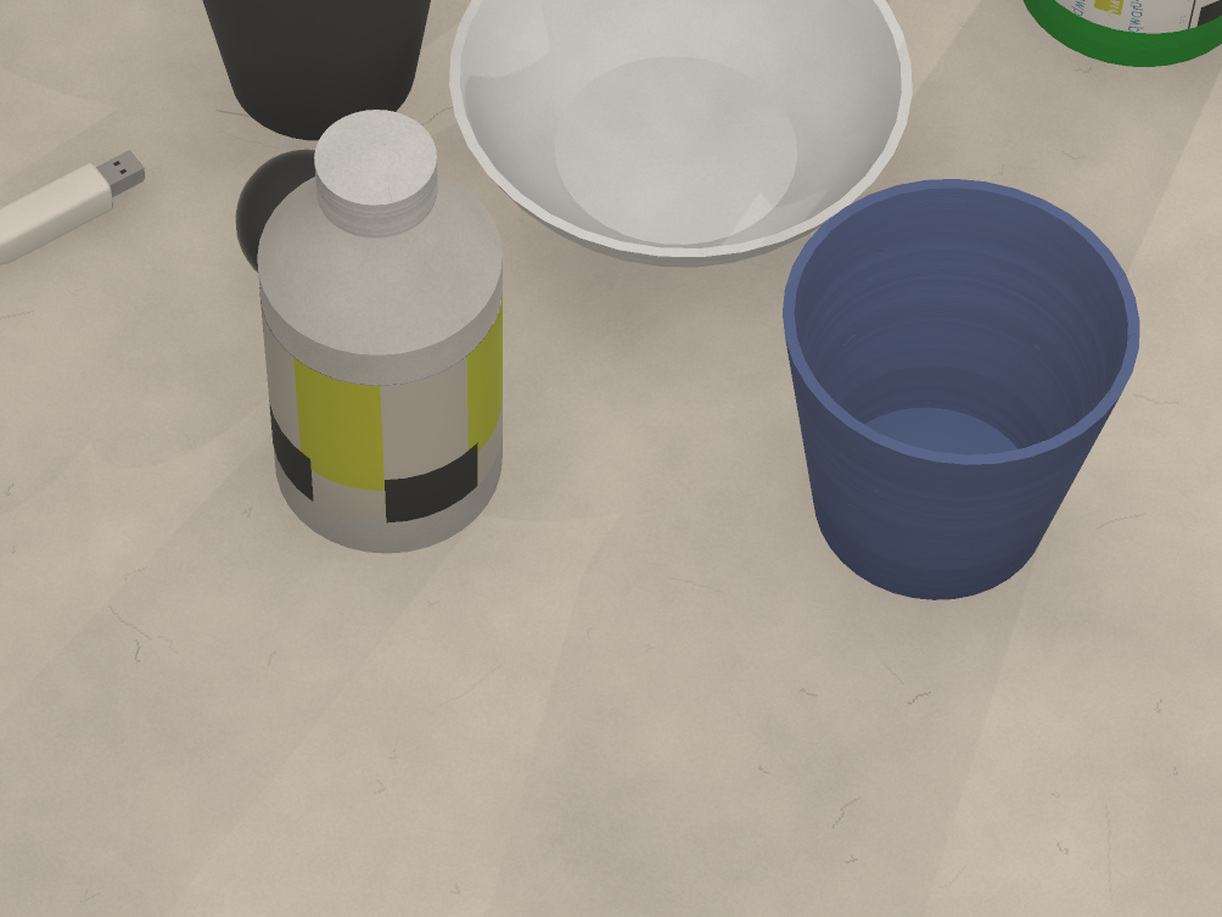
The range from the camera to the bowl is 110.1 cm.
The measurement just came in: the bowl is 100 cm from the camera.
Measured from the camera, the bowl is 100 cm away.
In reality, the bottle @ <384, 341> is 5.5 cm wide.
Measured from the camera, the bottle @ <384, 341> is 86.1 cm away.
